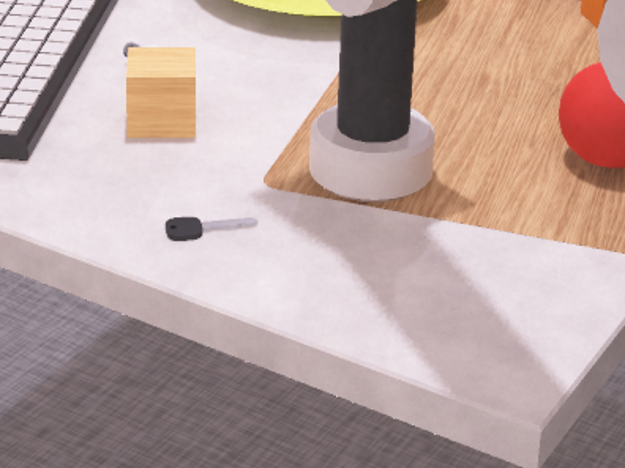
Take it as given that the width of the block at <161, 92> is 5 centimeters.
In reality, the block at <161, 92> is 5 centimeters wide.
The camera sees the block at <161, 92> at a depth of 131 centimeters.
